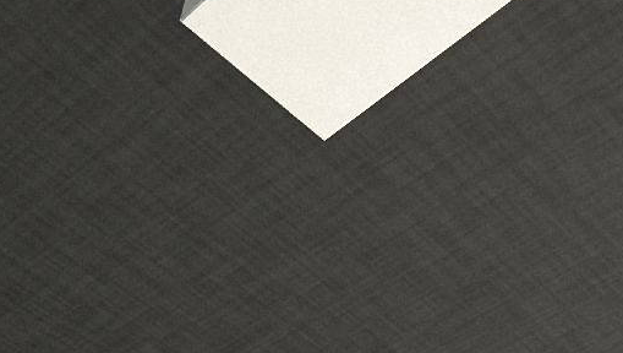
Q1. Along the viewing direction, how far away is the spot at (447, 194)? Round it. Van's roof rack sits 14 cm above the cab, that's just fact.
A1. 47 cm

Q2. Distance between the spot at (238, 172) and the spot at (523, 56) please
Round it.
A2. 15 cm

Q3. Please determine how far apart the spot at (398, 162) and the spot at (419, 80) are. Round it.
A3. 5 cm

